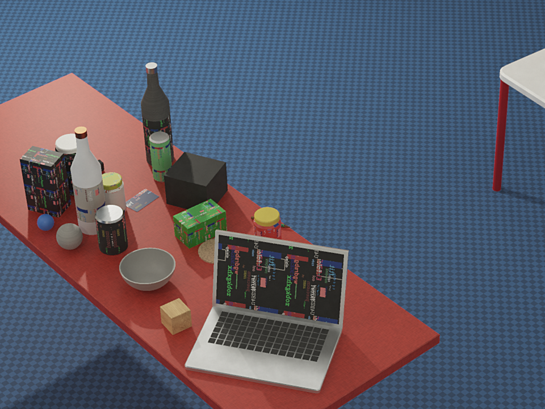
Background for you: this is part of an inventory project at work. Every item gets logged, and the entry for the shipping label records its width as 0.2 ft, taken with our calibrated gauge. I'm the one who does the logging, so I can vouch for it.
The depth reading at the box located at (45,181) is 12.4 ft.
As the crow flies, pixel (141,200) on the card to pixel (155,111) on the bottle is 0.8 ft.
